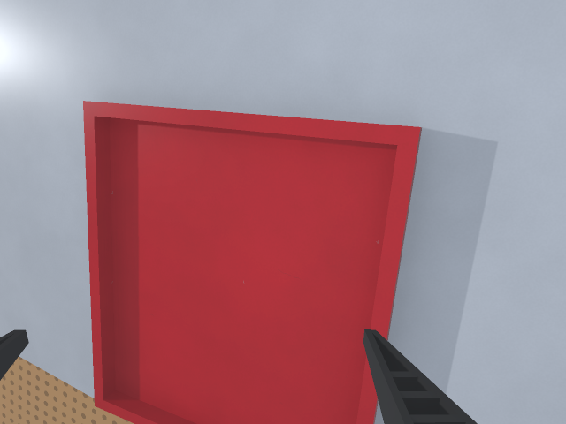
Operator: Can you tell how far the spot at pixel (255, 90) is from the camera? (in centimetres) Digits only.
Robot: 18
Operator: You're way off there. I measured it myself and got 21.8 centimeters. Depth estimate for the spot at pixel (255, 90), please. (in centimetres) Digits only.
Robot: 21.8
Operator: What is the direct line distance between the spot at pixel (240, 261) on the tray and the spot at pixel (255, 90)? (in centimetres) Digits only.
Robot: 10.3
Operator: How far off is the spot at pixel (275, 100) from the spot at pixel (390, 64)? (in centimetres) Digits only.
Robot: 6.3
